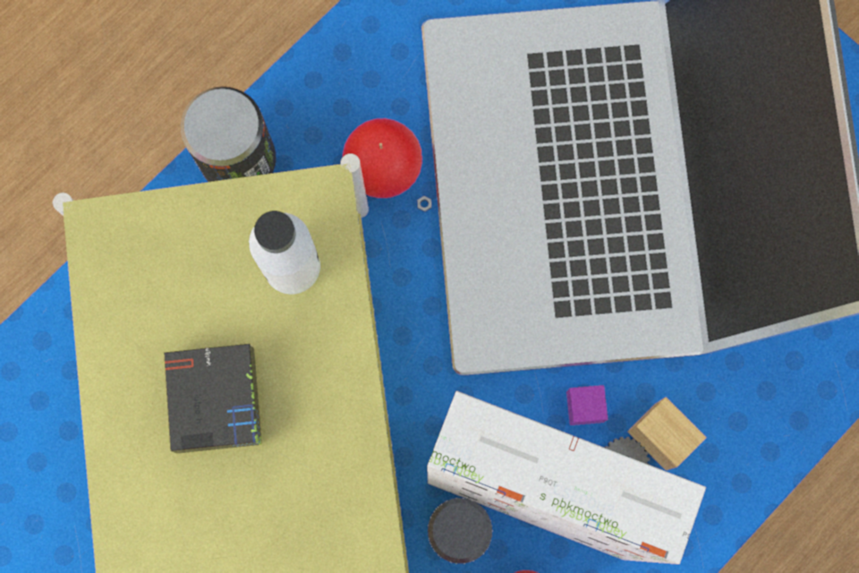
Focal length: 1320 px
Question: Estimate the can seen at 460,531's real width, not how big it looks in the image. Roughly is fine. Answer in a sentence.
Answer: The width of the can seen at 460,531 is 2 inches.

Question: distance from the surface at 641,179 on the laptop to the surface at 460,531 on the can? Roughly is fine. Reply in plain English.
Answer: Straight-line distance, the surface at 641,179 on the laptop to the surface at 460,531 on the can: 16 inches.

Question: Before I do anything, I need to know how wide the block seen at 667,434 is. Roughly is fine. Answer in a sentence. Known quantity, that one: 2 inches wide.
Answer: Edge to edge, the block seen at 667,434 spans 2 inches.

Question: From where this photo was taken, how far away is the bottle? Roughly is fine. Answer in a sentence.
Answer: The camera sees the bottle at a depth of 38 inches.

